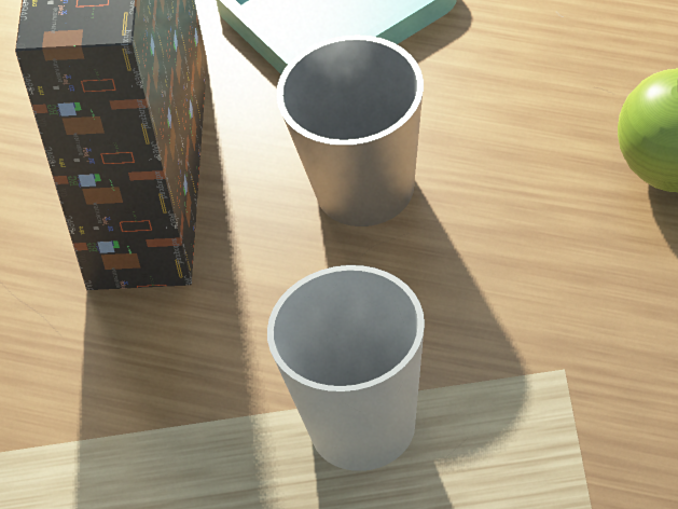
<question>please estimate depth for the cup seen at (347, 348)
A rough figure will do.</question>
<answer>1.3 m</answer>
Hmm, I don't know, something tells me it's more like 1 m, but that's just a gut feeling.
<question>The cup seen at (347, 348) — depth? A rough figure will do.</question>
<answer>1.3 m</answer>
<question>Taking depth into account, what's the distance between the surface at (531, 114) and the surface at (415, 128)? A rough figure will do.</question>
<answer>0.1 m</answer>
